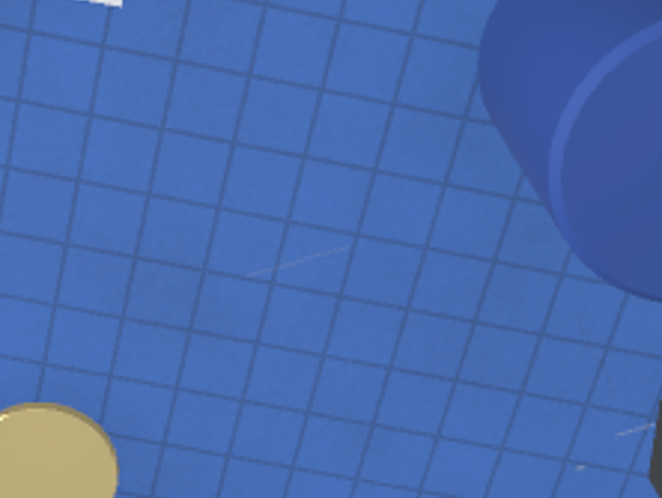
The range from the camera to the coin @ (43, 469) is 6.4 inches.
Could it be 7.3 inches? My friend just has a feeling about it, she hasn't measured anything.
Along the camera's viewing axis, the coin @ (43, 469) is 6.4 inches out.
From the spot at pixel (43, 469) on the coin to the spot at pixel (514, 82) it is 3.2 inches.
